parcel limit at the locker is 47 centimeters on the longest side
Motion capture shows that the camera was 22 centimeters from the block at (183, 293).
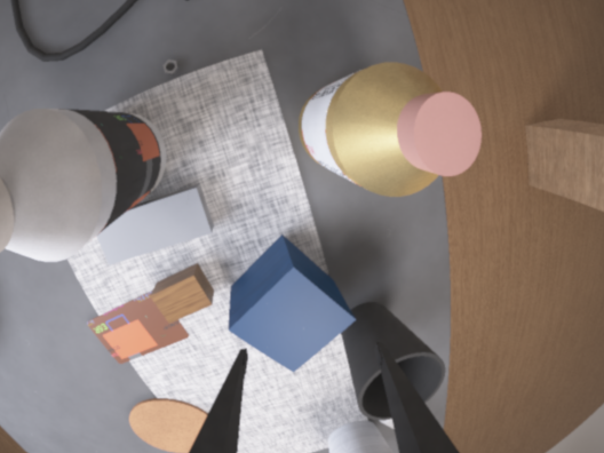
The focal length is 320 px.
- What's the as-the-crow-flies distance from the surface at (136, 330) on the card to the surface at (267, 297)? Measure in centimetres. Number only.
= 14.6
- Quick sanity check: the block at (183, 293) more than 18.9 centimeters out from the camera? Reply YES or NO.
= YES
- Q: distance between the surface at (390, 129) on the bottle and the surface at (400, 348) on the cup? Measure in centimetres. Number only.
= 15.1
